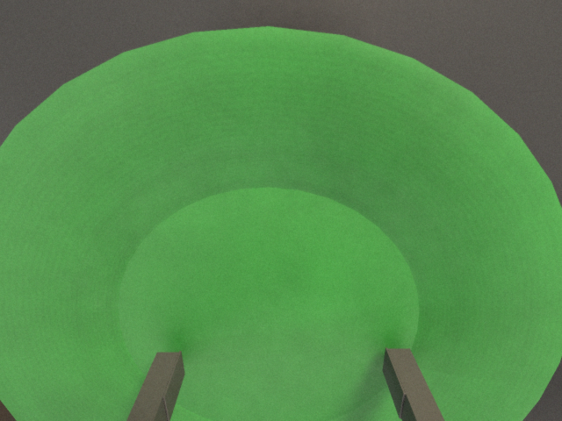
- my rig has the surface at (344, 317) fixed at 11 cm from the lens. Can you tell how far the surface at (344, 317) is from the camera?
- 11 cm
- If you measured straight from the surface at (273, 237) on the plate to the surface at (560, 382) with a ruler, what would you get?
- about 12.6 cm
